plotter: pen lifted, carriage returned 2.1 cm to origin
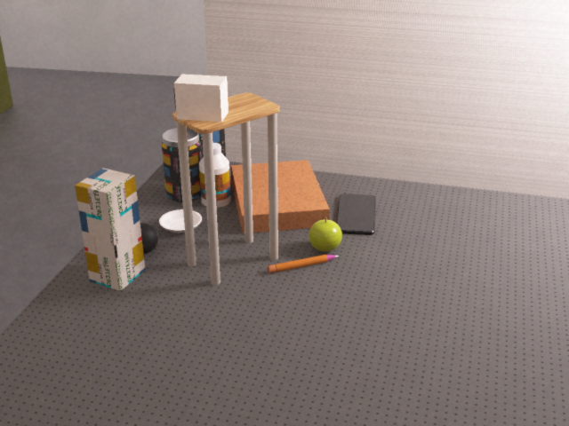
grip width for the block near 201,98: 7.9 cm
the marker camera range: 134.4 cm
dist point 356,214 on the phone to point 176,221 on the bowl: 35.2 cm
